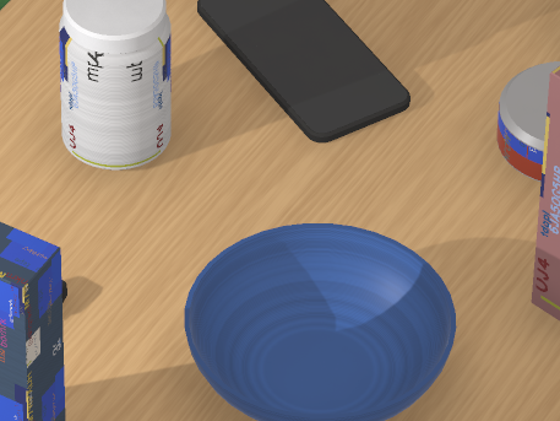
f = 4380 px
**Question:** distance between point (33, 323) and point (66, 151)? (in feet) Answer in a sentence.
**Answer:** I get 1 ft.

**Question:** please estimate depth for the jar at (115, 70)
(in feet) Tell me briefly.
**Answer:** About 9 ft from the camera.

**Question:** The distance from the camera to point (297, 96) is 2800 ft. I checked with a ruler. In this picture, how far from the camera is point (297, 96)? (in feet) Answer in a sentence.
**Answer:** I think there's been a mix-up: it looks like 9 ft, not 2800 ft.

